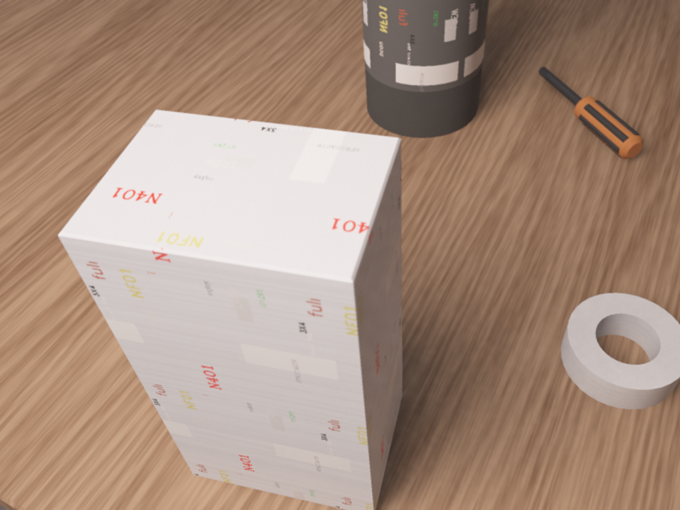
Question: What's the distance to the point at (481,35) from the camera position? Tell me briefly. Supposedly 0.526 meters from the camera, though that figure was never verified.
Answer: Close to 0.439 meters.

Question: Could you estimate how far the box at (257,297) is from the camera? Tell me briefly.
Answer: Somewhere near 0.188 meters.

